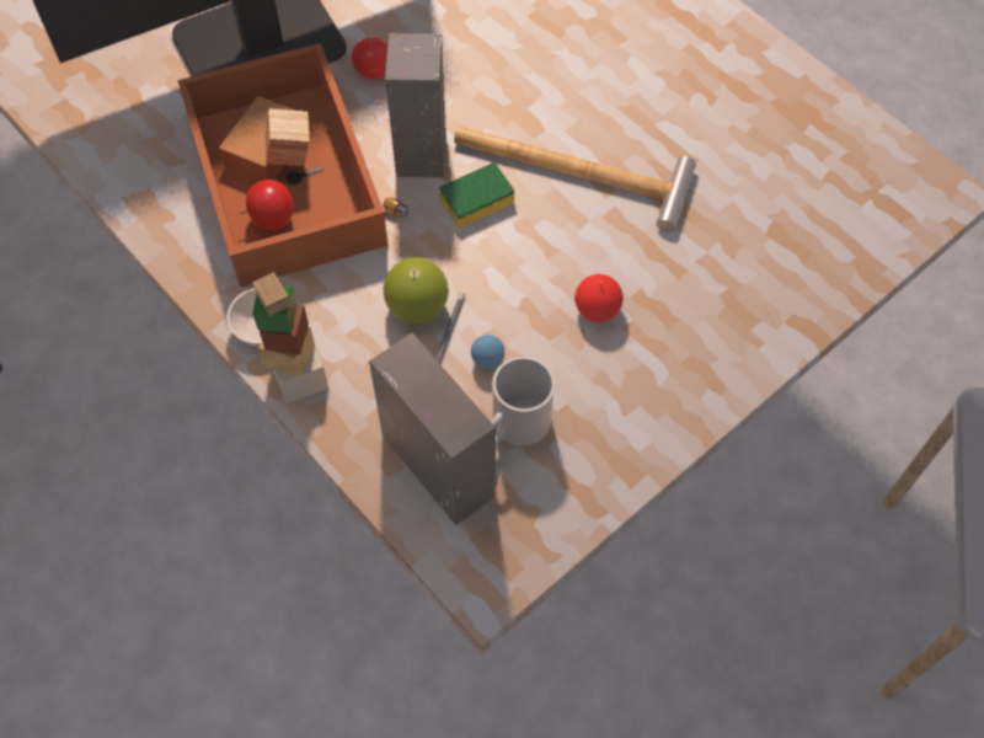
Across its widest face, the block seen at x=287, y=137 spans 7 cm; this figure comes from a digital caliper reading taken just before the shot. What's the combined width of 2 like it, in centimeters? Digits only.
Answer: 14
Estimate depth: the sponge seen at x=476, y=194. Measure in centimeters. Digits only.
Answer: 210
